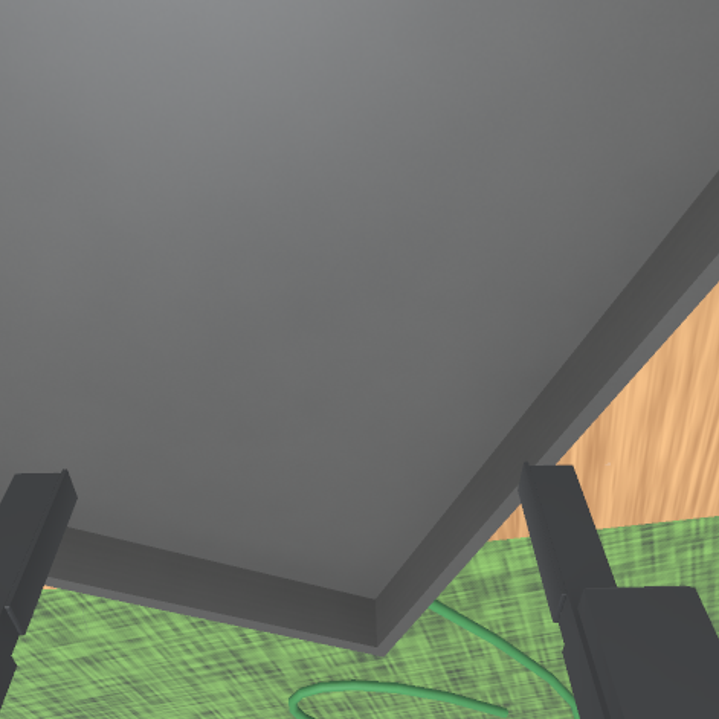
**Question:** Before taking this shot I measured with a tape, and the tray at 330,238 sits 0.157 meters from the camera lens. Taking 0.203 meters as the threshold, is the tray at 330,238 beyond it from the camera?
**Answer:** No.

